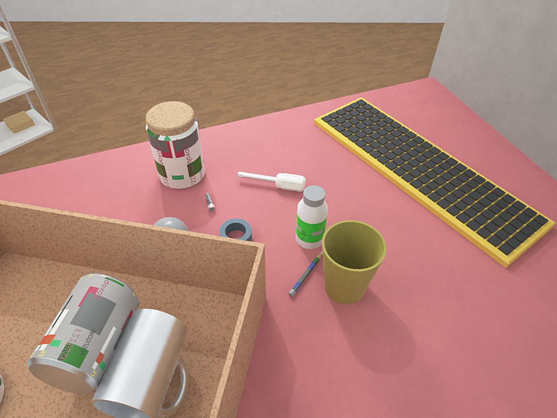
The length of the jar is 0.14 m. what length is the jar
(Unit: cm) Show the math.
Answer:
Actual size = 14.0 cm (your figure)
So the length is 14.0 cm.
